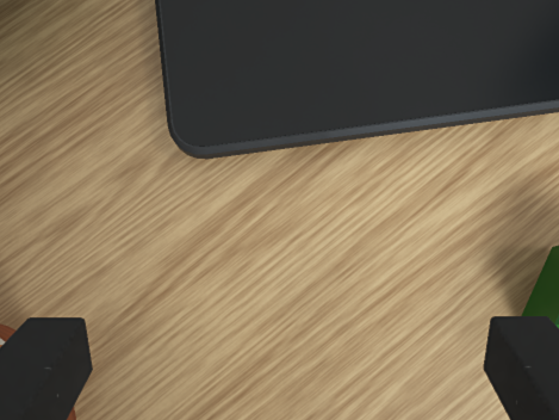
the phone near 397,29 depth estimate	167 mm
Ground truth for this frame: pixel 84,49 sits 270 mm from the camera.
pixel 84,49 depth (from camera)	270 mm
